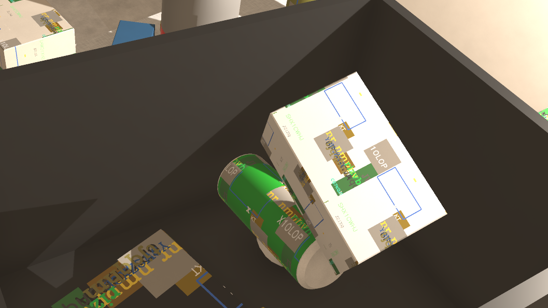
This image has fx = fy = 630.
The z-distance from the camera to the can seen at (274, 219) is 50.1cm.
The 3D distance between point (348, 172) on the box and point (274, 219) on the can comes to 10.1cm.
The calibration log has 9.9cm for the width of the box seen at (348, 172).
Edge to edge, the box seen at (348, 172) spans 9.9cm.
